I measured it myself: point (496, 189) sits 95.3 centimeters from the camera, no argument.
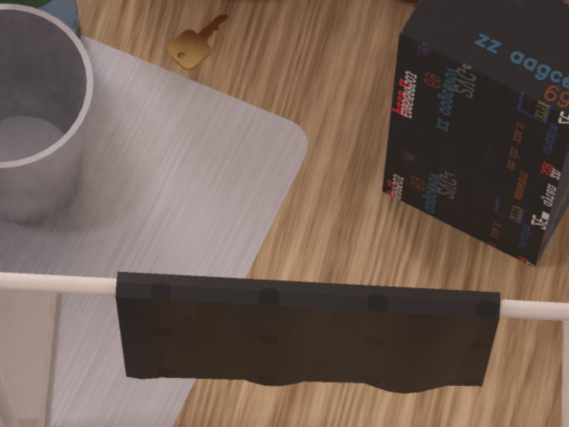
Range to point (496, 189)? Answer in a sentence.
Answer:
Relative to the camera, point (496, 189) sits at a depth of 95.3 centimeters.
